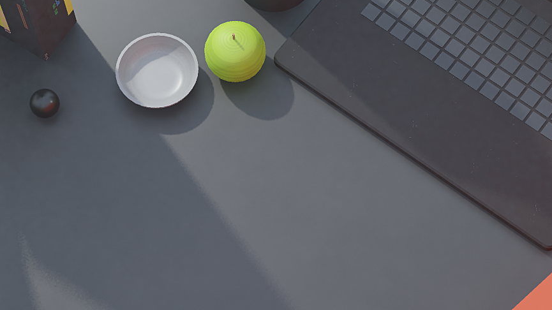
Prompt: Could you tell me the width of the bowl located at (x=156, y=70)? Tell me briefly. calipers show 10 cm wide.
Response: 10 cm, going by the figure you gave.

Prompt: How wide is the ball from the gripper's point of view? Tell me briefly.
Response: 4 cm wide.

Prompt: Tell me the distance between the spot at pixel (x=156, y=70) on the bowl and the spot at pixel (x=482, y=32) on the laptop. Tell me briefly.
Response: I get 40 cm.

